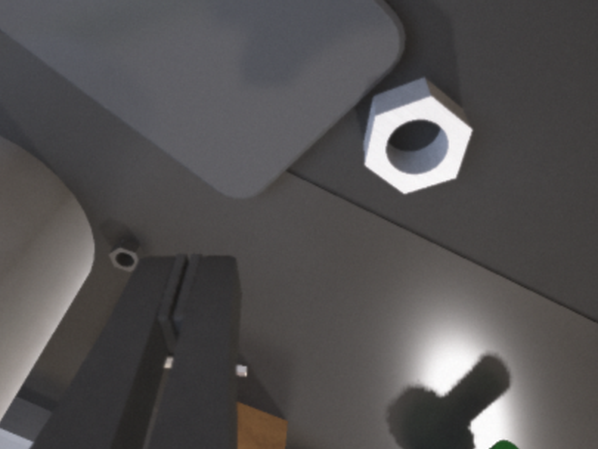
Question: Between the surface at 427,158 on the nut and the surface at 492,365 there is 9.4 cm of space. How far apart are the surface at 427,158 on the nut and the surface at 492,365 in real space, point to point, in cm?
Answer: 9.4

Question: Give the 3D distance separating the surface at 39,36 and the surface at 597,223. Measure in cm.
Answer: 15.1

